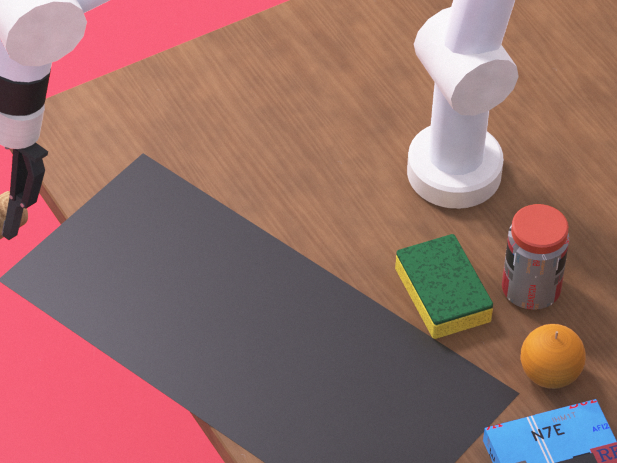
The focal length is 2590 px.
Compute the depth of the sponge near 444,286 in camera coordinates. 2.76 m
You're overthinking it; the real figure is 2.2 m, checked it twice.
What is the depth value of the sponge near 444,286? 2.2 m
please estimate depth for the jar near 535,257 2.16 m
